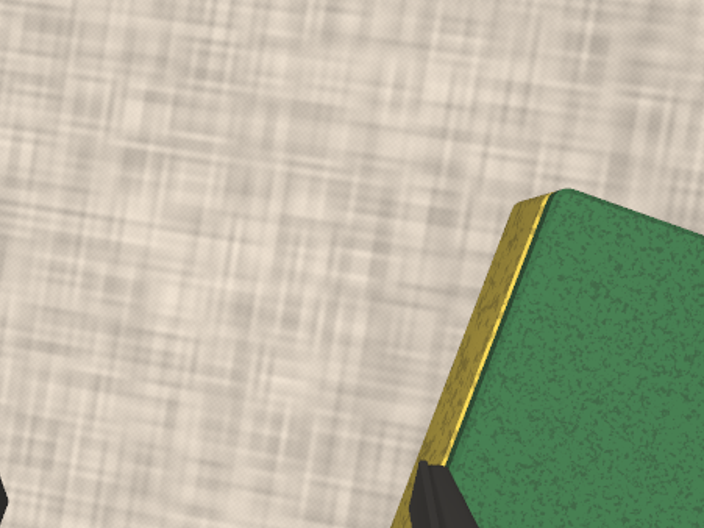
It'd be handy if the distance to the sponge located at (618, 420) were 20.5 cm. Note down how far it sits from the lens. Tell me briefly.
I'd estimate 12.7 cm.
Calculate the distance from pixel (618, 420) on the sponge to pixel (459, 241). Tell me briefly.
It comes to 5.4 cm.
